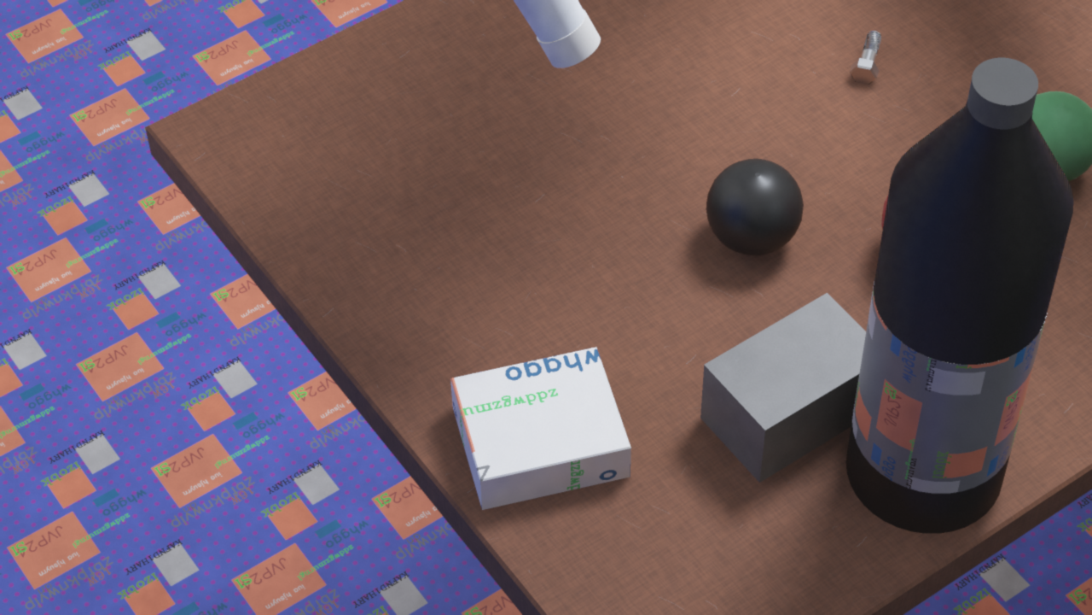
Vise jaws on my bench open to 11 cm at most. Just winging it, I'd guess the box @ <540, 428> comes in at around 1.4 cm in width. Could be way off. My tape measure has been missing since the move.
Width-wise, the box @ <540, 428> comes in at 8.8 cm.
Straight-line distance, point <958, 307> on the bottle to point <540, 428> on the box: 27 cm.
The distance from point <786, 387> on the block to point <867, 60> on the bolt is 29.7 cm.
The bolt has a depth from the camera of 144.3 cm.
